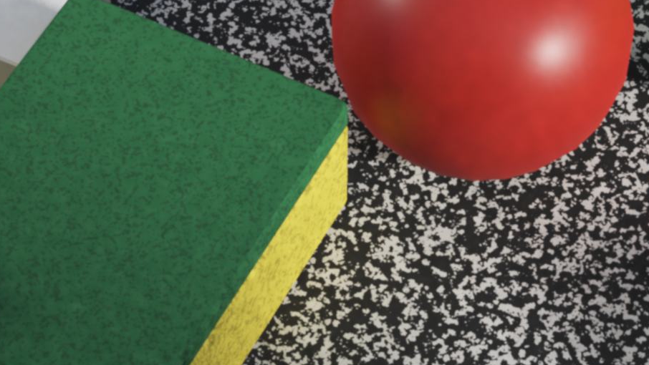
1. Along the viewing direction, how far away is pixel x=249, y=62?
about 549mm
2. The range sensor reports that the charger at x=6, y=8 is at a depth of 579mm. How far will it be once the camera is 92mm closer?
487mm
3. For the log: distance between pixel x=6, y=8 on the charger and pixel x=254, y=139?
about 78mm
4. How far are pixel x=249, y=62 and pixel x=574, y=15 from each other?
about 71mm
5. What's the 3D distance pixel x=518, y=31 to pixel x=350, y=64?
about 39mm
